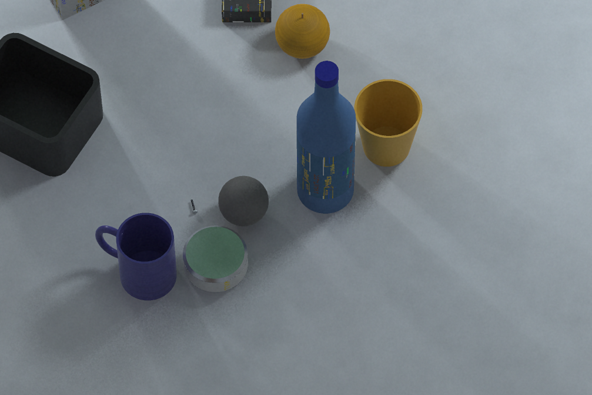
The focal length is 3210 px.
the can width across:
0.08 metres
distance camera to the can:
4.2 metres
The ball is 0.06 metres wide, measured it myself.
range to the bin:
4.03 metres
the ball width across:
0.06 metres
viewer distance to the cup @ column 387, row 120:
3.99 metres
